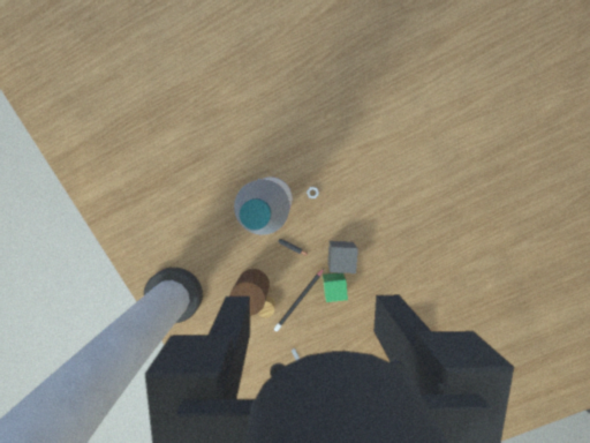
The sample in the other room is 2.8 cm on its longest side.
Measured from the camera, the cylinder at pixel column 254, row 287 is 40 cm away.
